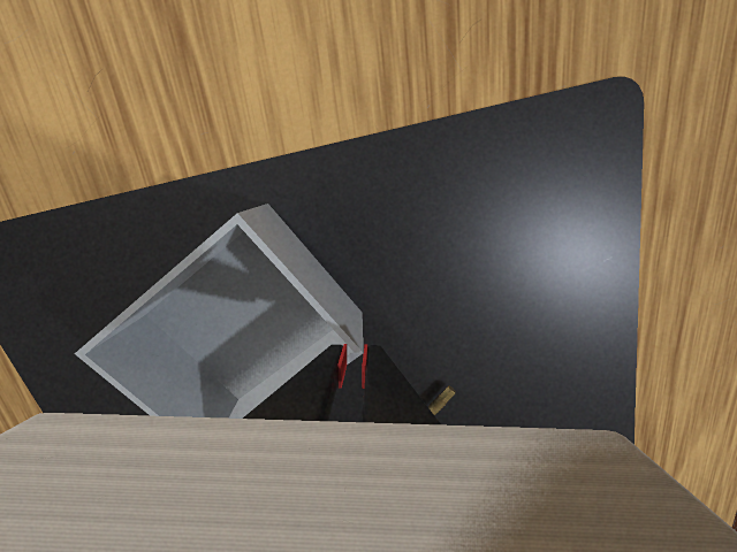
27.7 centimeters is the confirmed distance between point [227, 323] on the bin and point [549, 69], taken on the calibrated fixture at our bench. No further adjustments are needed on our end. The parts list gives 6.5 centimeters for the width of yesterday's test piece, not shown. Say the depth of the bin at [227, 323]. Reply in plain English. It's 24.4 centimeters away.
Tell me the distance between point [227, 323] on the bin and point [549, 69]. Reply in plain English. 27.7 centimeters
